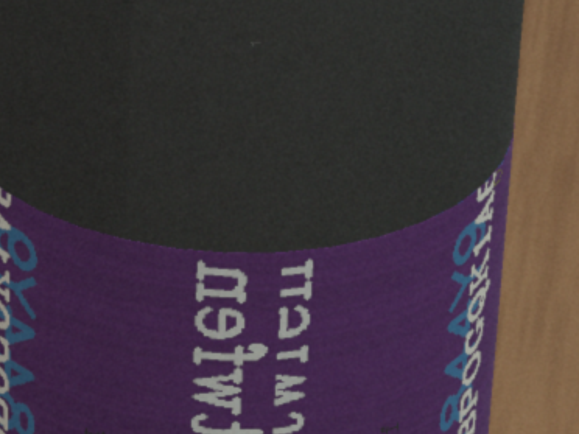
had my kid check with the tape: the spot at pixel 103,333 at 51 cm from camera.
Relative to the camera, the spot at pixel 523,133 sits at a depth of 83 cm.
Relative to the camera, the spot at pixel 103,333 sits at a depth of 51 cm.
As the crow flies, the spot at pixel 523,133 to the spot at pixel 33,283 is 32.9 cm.
